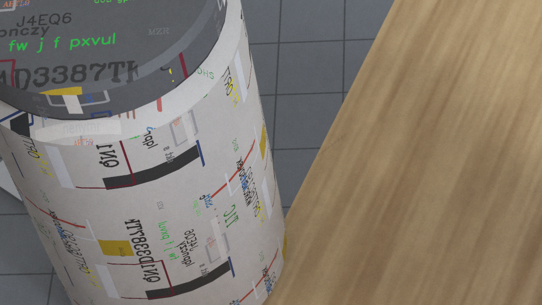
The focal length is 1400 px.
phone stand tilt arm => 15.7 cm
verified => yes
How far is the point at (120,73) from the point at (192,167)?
My estimate is 4.6 cm.
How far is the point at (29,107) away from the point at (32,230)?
Straight line: 15 cm.
